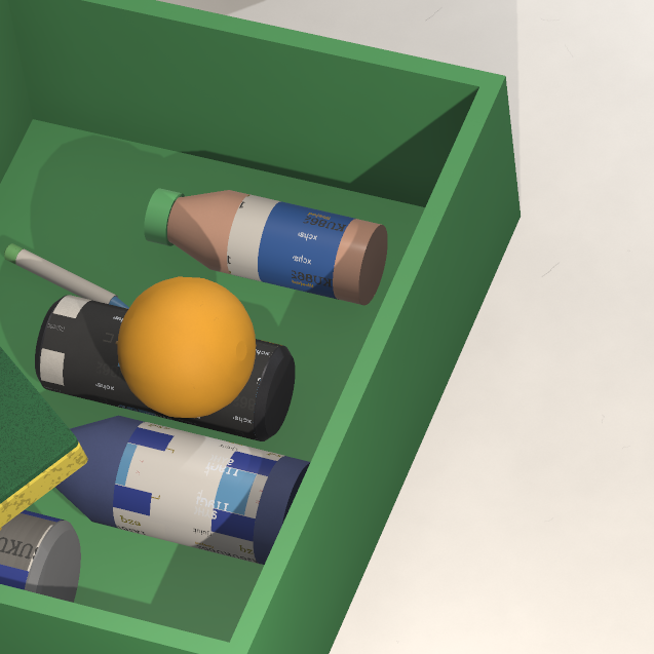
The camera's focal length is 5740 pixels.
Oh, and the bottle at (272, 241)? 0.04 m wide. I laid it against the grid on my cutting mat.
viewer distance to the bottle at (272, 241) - 2.83 m
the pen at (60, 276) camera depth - 2.87 m
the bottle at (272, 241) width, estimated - 0.04 m
